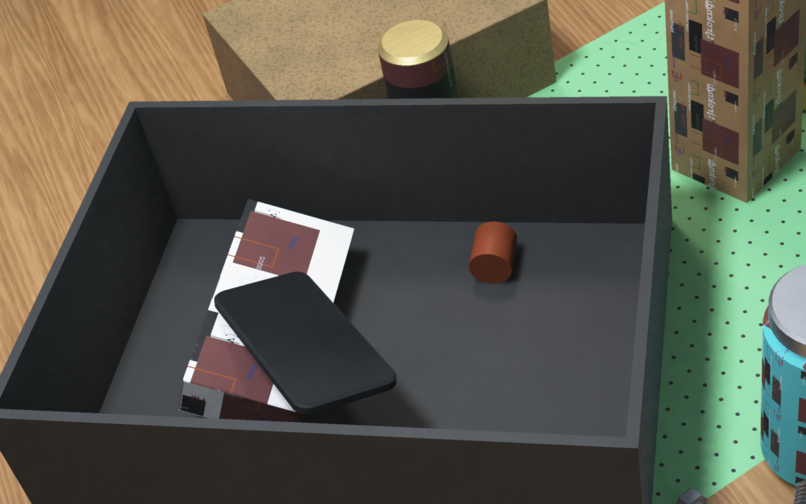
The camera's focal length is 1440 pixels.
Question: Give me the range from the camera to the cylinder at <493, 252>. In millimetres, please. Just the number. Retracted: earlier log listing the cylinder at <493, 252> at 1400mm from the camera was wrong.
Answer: 1033

